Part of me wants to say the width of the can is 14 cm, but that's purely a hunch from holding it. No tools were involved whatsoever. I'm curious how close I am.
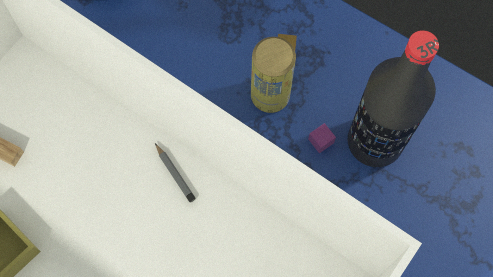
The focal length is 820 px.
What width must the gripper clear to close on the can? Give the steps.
Distance from the camera ≈ 100.4 cm
Edges: (251, 74), (293, 75)
Apparent size = √((293 - 251)² + (75 - 74)²) = 42 px
Real size = distance from the camera × apparent size / focal length = 100.4 × 42 / 820 = 5.1 cm
